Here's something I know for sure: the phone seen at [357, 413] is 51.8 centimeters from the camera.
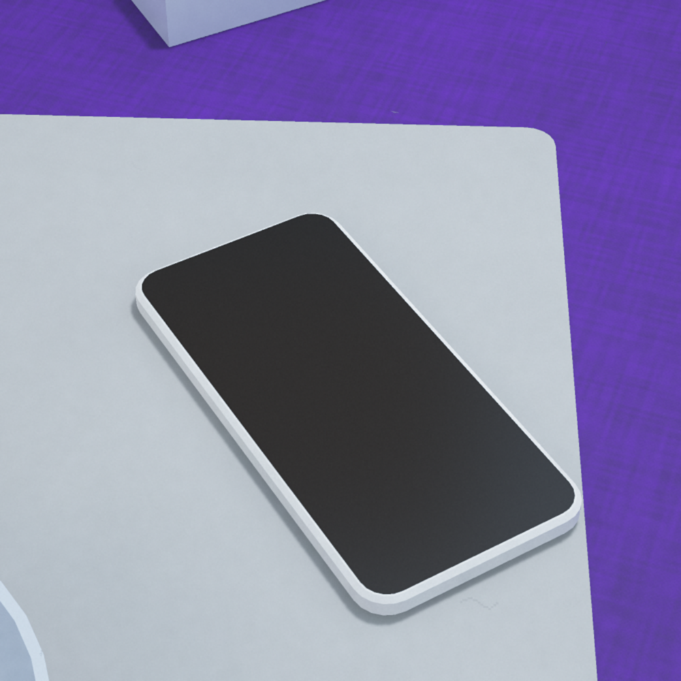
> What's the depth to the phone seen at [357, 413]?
It's 51.8 centimeters.
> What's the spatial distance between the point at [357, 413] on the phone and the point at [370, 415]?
0.4 centimeters
